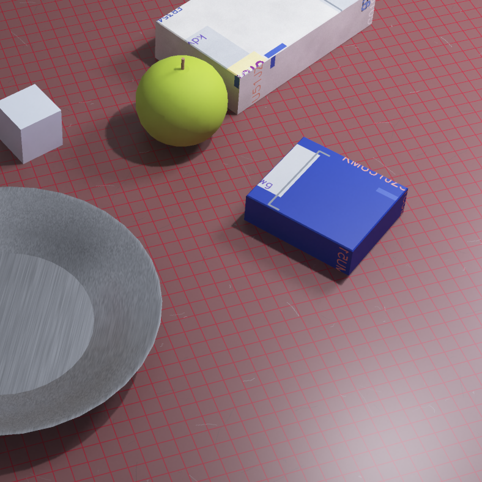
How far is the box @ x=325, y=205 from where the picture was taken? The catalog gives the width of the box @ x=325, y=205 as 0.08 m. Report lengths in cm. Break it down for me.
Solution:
Actual span = 8.0 cm (your figure)
Edges: (268, 173), (382, 234)
Span in pixels = sqrt((382 - 268)**2 + (234 - 173)**2) = 129 px
Focal length ~ 1450 px
Distance from the camera = focal length * actual span / span in pixels = 1450 * 8.0 / 129 = 89.9 cm
